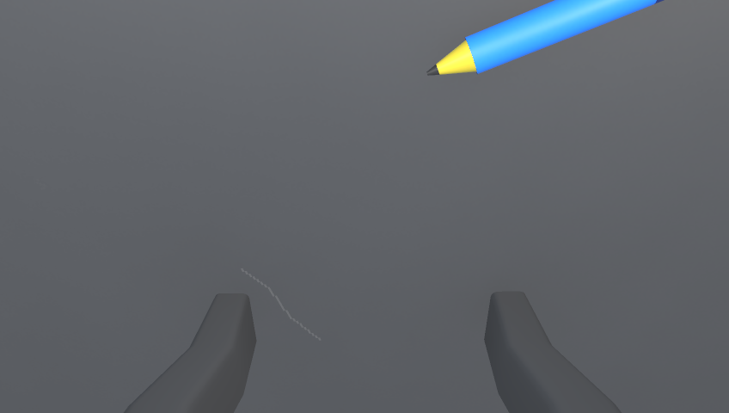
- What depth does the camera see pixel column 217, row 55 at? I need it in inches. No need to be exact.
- 5 inches
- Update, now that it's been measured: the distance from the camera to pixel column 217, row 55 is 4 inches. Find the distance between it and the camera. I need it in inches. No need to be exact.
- 4 inches
